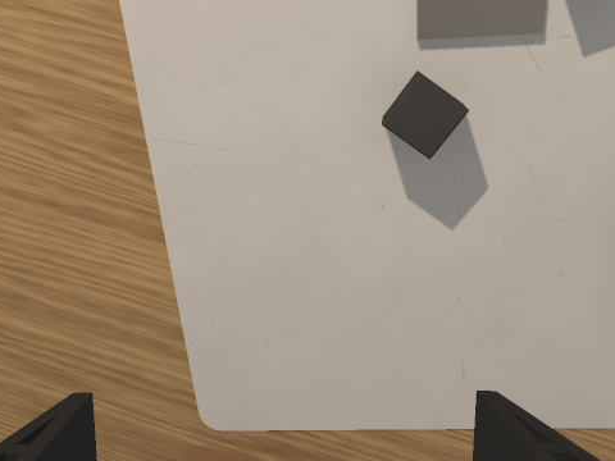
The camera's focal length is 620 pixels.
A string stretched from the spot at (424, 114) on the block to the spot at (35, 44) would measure 26.2 centimeters.
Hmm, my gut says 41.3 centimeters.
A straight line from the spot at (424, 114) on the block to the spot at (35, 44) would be 26.2 centimeters long.
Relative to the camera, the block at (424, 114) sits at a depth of 36.1 centimeters.
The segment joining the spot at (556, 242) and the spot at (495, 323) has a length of 6.8 centimeters.
